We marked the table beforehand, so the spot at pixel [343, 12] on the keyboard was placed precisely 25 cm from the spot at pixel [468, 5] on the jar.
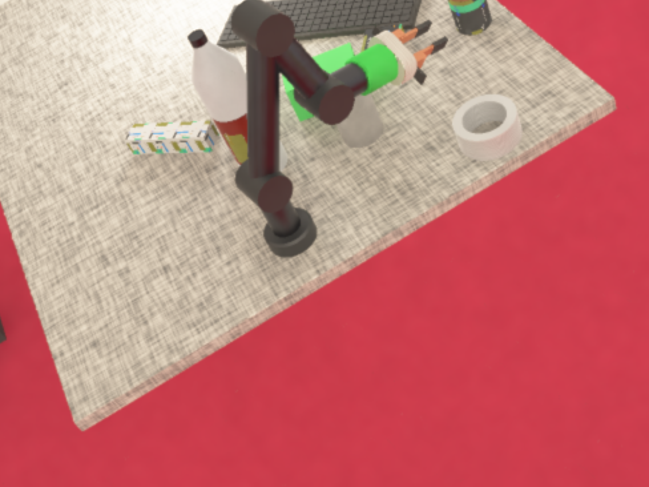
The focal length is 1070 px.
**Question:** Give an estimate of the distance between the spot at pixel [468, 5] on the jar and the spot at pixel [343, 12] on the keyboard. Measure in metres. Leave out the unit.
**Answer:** 0.25

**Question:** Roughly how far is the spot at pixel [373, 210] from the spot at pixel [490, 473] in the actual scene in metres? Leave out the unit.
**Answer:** 0.53

